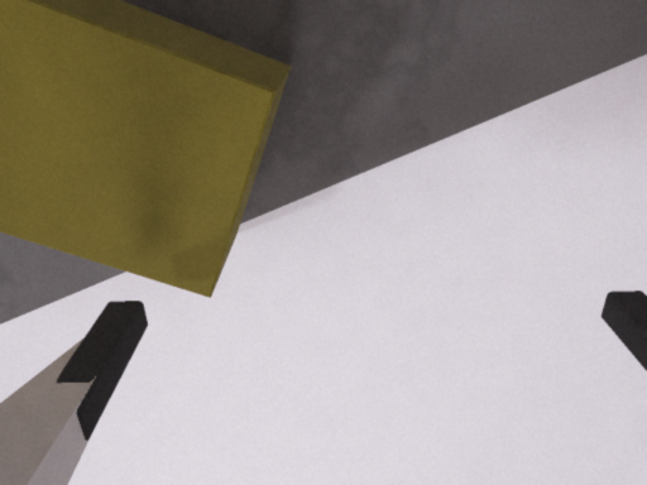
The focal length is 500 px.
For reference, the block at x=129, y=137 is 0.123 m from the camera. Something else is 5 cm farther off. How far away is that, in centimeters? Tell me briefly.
That would be 17.3 cm.
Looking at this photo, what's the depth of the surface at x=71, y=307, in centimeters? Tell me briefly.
19.9 cm from the camera.
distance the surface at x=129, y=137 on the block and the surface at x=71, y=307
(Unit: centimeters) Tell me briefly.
10.6 cm
